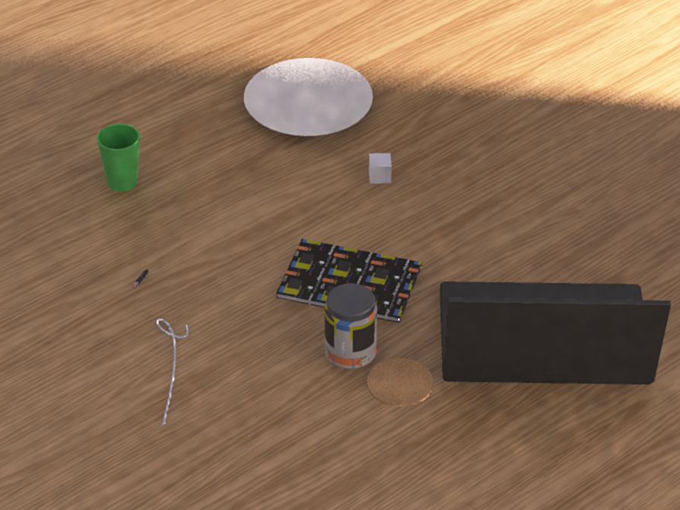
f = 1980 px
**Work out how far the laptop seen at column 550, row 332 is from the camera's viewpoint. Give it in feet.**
9.4 feet.

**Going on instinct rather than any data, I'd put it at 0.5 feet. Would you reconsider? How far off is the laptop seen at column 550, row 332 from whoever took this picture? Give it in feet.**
9.4 feet.

